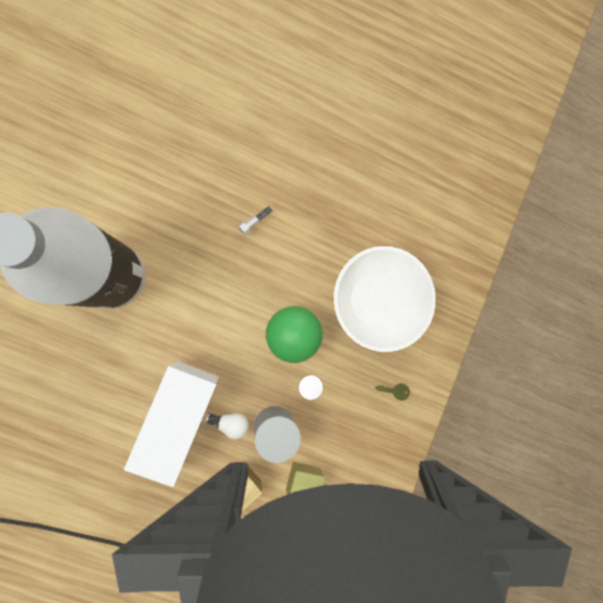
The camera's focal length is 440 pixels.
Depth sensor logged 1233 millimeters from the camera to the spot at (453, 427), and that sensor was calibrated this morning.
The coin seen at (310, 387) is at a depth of 461 millimeters.
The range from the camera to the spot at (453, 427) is 1233 millimeters.
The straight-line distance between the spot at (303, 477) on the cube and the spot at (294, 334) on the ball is 145 millimeters.
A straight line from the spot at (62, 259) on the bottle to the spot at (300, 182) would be 261 millimeters long.
